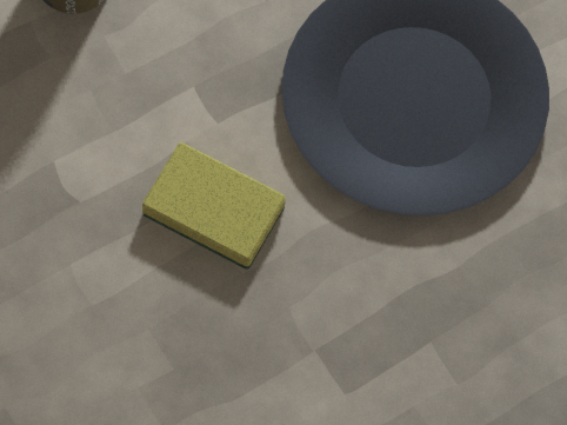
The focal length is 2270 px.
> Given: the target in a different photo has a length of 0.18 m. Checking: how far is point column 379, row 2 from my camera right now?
2 m.
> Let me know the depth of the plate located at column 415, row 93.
1.97 m.
